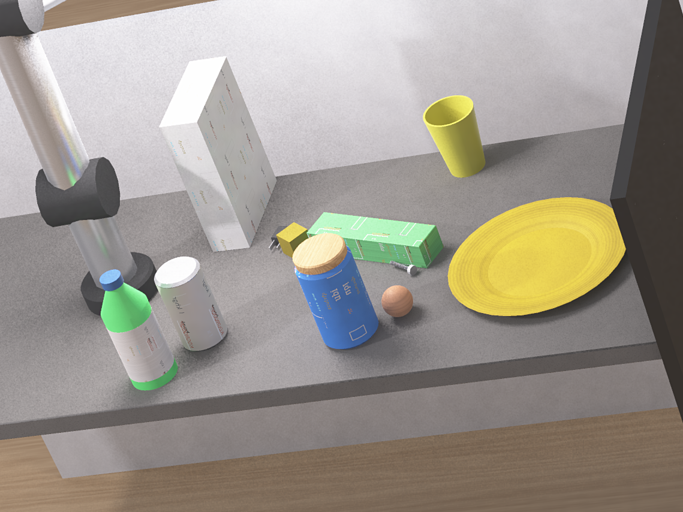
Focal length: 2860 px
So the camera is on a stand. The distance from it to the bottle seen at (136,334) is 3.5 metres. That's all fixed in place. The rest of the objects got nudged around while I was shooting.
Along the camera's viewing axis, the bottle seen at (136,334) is 3.5 metres out.
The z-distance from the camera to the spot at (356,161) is 4.06 metres.
